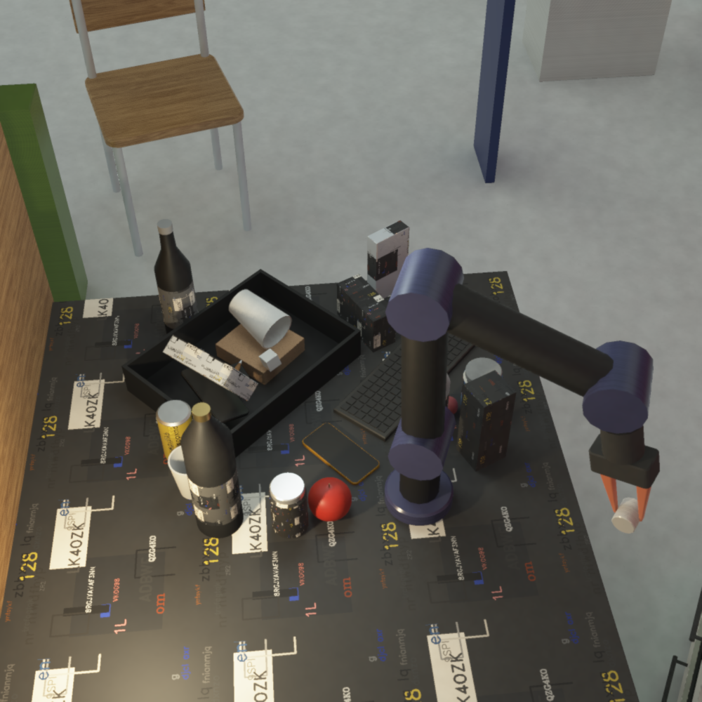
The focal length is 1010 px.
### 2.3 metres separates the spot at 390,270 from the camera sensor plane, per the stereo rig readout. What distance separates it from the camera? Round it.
2.3 metres, going by the figure you gave.

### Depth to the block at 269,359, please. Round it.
2.1 metres from the camera.

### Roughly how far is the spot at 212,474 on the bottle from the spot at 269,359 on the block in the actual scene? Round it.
Straight line: 0.4 metres.

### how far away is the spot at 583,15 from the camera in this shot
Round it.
4 metres from the camera.

